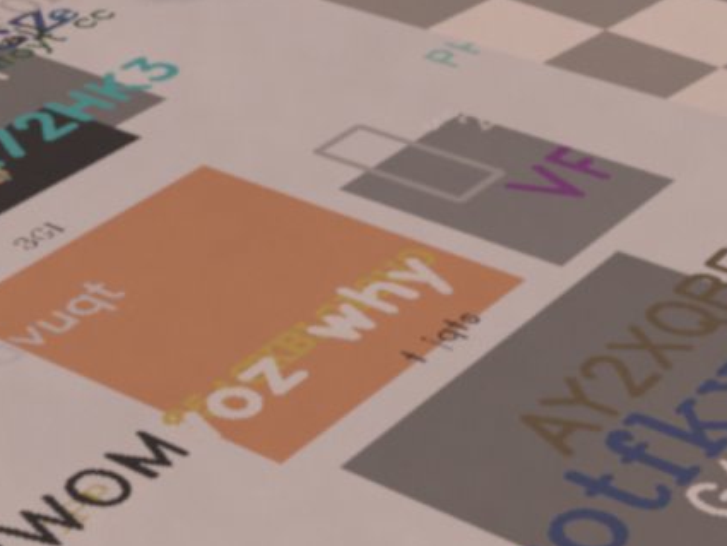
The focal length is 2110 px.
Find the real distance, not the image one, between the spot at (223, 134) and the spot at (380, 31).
I'd say 0.059 meters.
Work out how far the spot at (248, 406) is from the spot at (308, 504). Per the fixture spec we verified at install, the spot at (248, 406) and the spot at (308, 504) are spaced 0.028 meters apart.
From what you told me, 0.028 meters.
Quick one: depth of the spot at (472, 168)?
It's 0.408 meters away.
